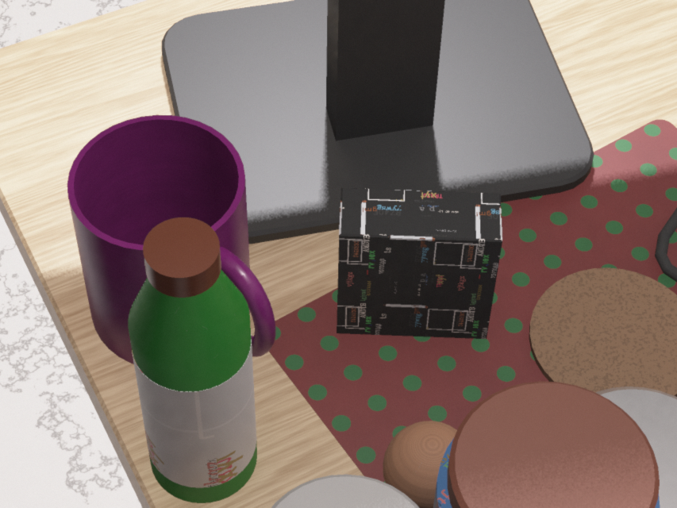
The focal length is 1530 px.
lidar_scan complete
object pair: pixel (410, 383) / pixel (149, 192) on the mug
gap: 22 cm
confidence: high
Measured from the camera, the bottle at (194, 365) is 84.2 cm away.
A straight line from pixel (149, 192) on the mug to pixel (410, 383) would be 22 cm long.
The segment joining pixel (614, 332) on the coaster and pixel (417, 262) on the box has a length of 16 cm.
